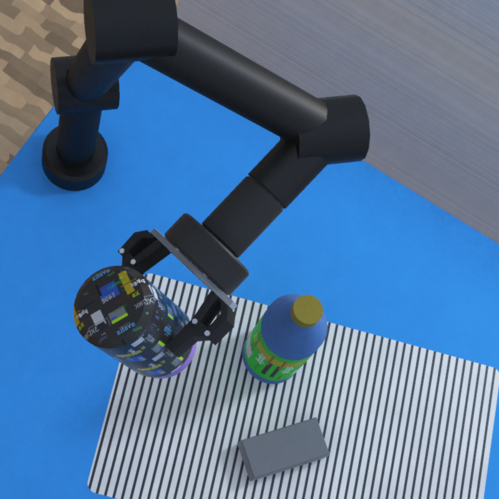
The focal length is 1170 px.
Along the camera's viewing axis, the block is 124.2 centimetres out.
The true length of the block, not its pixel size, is 9.1 centimetres.
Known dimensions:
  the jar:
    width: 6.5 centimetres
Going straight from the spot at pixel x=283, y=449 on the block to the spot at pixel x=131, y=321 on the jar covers 39.5 centimetres.
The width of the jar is 6.5 centimetres.
